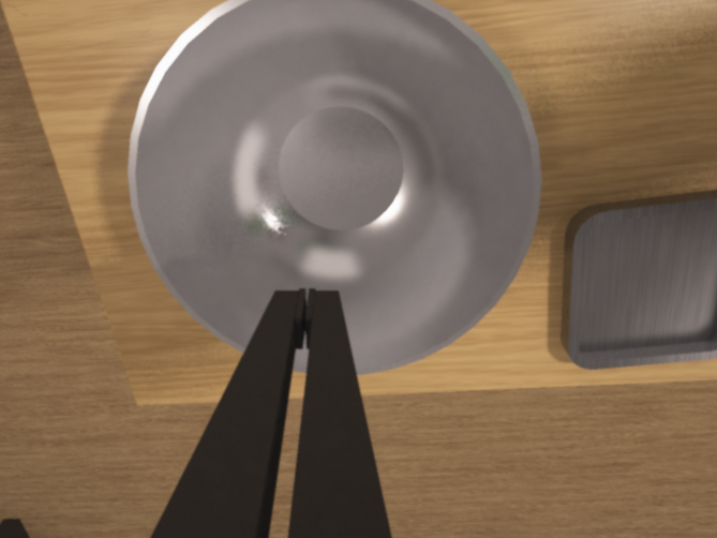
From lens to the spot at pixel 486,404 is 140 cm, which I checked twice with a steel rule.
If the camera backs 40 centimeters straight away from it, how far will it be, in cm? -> 180 centimeters
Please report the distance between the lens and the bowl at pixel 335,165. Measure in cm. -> 26.3 centimeters
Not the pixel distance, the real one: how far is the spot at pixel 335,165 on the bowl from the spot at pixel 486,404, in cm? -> 128.1 centimeters
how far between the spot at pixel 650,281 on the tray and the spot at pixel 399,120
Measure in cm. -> 17.9 centimeters
